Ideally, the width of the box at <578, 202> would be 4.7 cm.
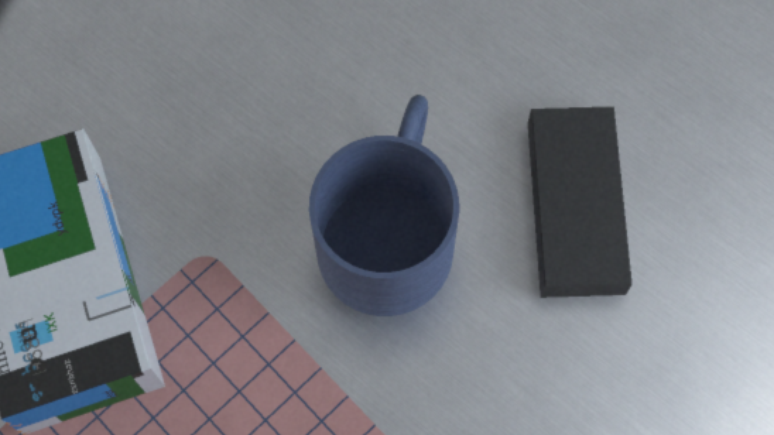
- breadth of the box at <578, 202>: 4.8 cm.
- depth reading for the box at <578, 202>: 74.5 cm.
